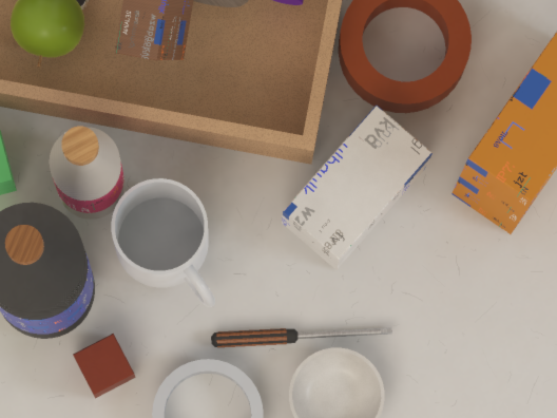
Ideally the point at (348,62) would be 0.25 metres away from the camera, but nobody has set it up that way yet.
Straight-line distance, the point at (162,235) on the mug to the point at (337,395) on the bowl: 0.21 metres.
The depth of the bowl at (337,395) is 2.93 metres.
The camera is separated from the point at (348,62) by 2.92 metres.
